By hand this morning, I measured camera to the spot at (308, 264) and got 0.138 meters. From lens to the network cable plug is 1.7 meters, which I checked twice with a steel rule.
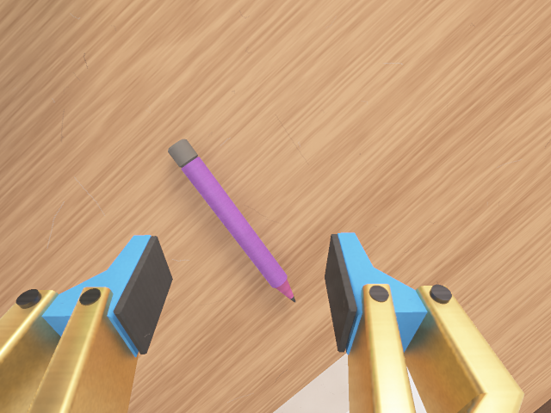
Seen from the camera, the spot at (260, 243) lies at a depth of 0.124 meters.
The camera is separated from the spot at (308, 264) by 0.138 meters.
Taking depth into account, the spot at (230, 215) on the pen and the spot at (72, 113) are 0.074 meters apart.
